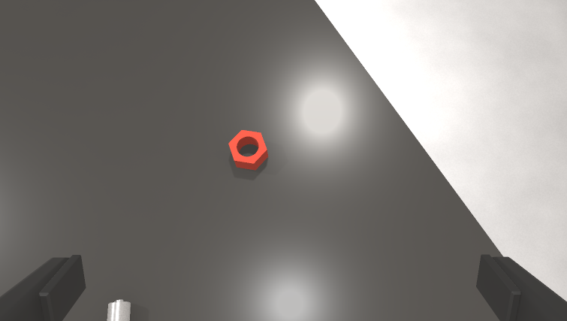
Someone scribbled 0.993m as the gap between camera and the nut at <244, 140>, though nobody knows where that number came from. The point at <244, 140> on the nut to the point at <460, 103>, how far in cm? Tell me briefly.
About 13.2 cm apart.
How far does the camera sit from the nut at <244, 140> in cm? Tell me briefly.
About 26.1 cm from the camera.
